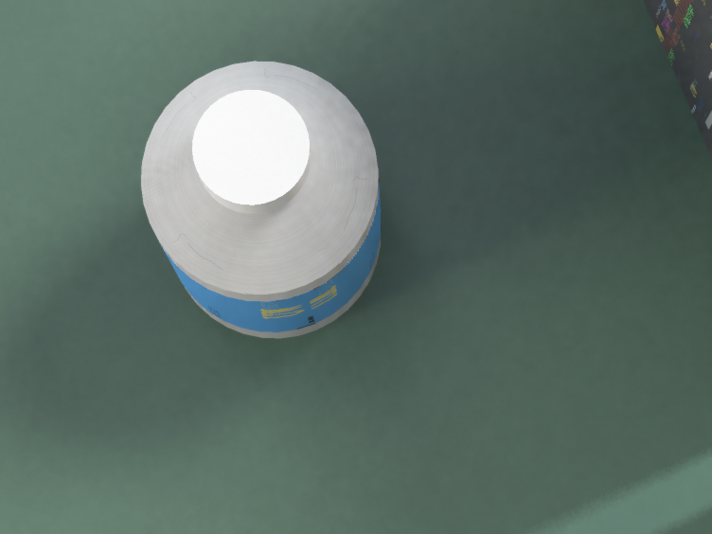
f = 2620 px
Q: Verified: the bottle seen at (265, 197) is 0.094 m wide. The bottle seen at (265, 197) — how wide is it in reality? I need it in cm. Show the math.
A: Physical size ≈ 9.4 cm (given)
There's nothing to calculate: the width is 9.4 cm.
